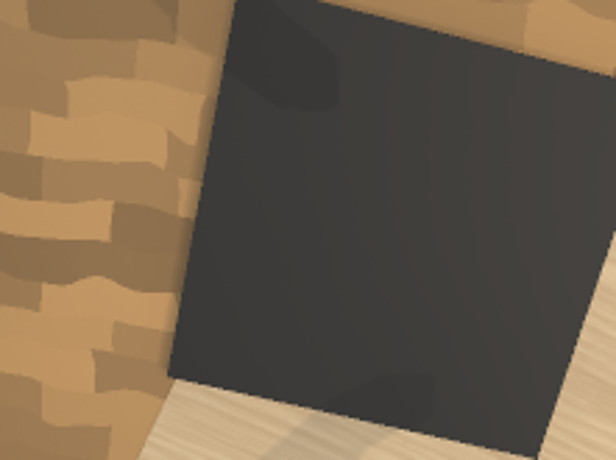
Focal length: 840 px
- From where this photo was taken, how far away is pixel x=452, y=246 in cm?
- The depth is 18.5 cm.
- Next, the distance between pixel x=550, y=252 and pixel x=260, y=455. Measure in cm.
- I get 8.6 cm.
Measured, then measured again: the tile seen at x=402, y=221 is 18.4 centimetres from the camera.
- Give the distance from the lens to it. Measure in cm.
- 18.4 cm.
